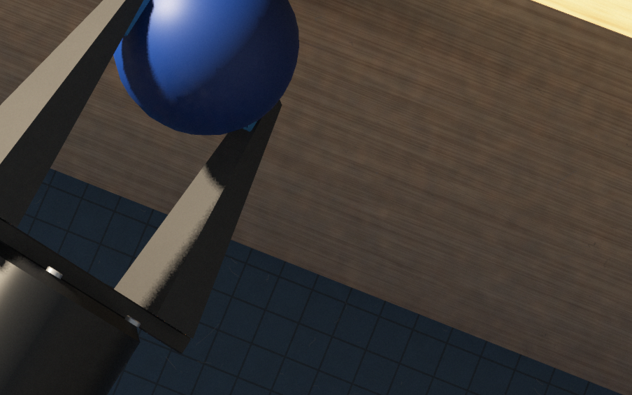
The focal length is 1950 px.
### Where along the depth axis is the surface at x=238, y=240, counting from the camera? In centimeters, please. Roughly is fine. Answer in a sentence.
The surface at x=238, y=240 sits about 137cm away.

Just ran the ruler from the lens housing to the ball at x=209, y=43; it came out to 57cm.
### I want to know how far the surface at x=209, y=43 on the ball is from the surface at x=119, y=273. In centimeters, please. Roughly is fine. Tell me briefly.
Straight line: 82cm.

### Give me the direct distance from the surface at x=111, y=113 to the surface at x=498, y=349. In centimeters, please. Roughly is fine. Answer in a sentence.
I get 42cm.

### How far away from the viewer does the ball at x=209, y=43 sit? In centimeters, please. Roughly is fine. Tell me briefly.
Using the given value, 57cm.

